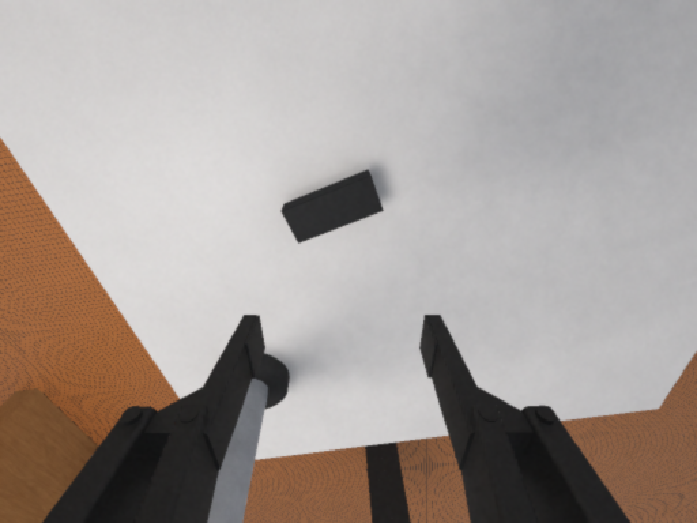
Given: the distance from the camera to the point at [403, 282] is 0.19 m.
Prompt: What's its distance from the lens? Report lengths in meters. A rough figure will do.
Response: 0.19 m

